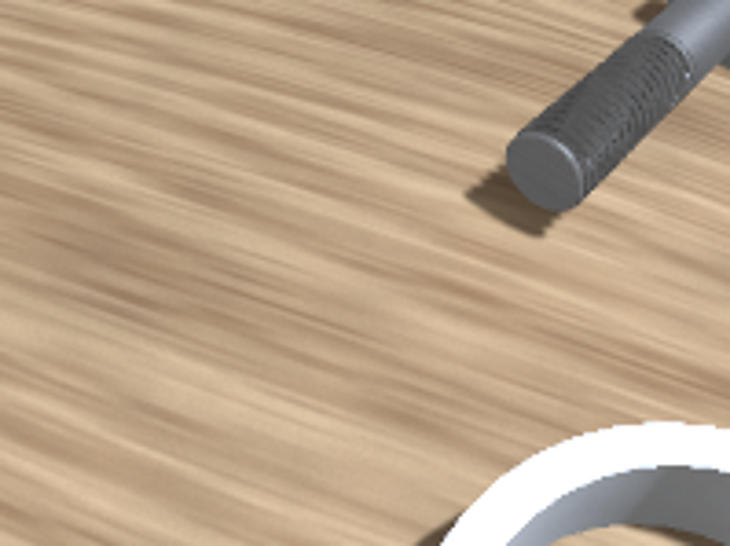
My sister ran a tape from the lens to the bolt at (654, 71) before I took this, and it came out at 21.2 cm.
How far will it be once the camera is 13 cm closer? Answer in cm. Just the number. 8.2
